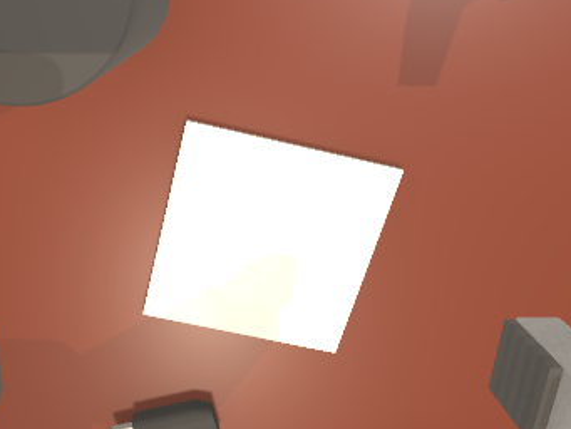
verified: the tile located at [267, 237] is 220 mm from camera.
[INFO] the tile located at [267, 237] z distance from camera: 220 mm.
